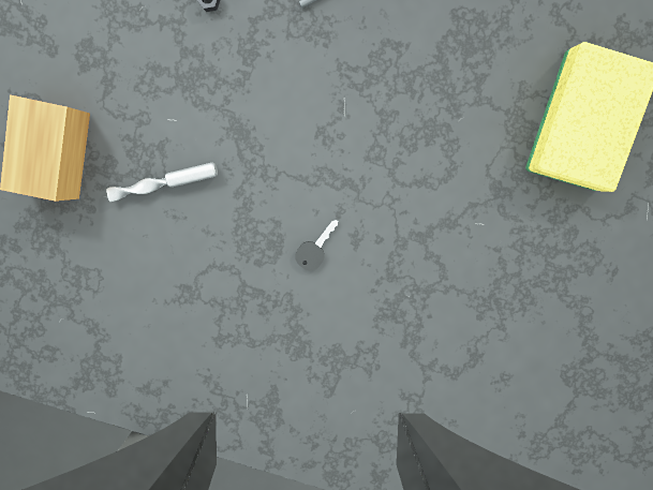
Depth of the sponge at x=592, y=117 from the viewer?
Around 36.3 cm
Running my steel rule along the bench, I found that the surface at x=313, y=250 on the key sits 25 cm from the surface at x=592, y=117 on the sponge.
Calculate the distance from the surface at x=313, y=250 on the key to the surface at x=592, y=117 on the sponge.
25 cm
